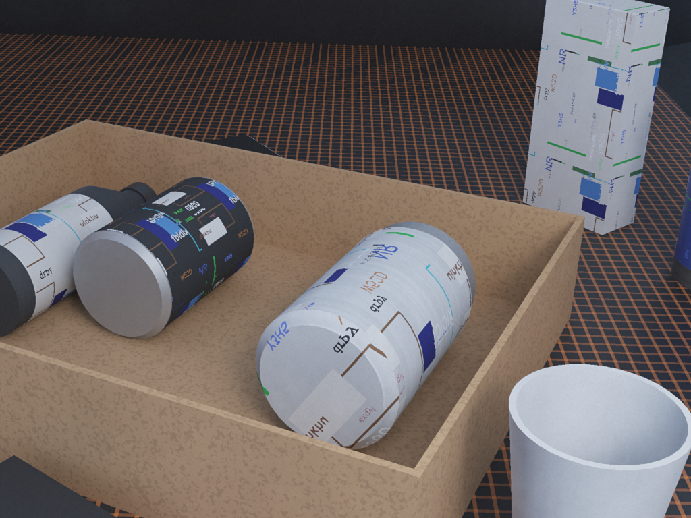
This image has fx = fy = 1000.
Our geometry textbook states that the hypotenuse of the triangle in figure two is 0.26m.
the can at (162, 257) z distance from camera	0.6m.
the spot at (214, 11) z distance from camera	1.33m.
